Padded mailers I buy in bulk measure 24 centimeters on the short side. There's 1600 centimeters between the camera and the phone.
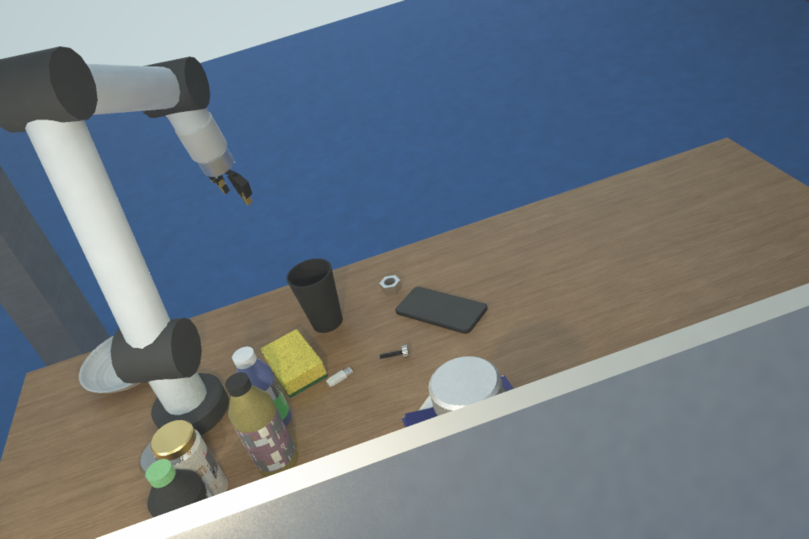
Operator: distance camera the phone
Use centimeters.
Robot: Roughly 112.5 centimeters. The 1600 centimeters figure must have the wrong number or unit.
